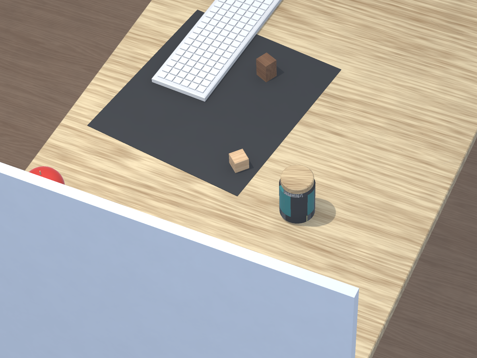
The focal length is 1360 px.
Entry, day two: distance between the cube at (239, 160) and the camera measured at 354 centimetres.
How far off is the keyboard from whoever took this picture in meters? 3.85 m
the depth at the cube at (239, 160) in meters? 3.54 m
